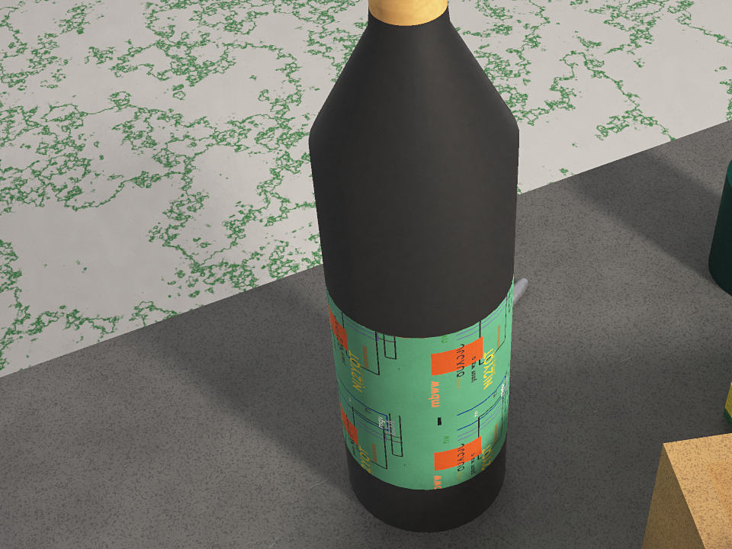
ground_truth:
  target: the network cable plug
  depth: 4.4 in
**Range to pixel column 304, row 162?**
Pixel column 304, row 162 sits 80.7 in from the camera.

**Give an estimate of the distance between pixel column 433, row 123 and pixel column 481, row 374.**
Between pixel column 433, row 123 and pixel column 481, row 374, the distance is 5.6 in.

